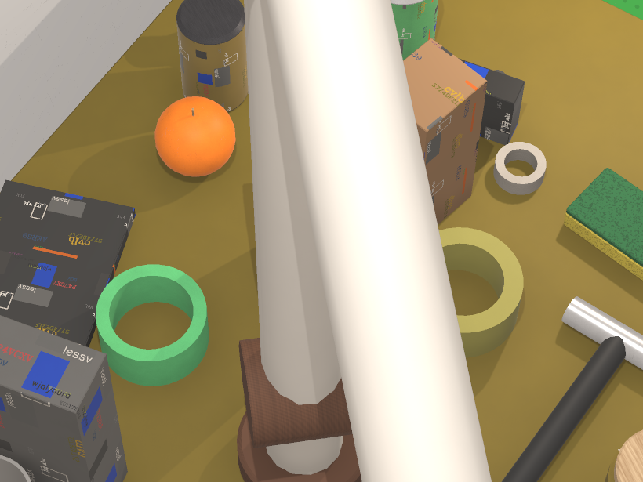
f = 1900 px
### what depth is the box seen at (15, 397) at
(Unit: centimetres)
148

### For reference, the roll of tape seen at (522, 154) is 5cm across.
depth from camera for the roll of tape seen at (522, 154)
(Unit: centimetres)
192

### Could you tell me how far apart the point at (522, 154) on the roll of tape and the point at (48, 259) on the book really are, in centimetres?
49

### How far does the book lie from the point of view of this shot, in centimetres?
185

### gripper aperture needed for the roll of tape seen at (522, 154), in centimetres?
5

